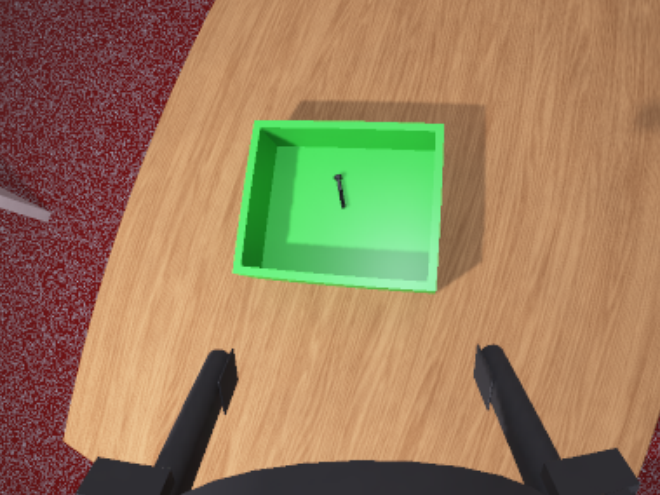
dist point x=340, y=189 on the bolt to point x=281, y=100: 4.3 inches.
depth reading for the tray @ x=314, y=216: 15.9 inches.
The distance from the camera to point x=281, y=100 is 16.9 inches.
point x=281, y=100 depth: 16.9 inches.
